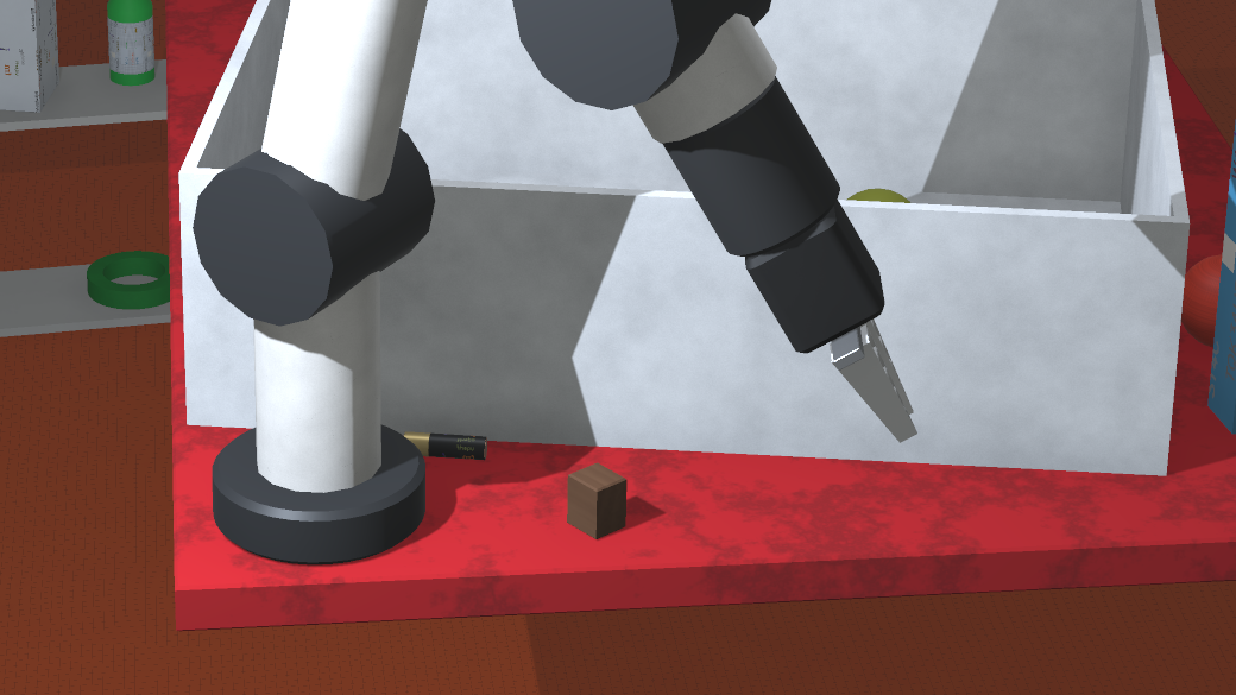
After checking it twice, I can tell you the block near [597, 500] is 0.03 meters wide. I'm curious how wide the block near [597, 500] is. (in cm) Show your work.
Physical size ≈ 3.0 cm (your figure)
There's nothing to calculate: the width is 3.0 cm.
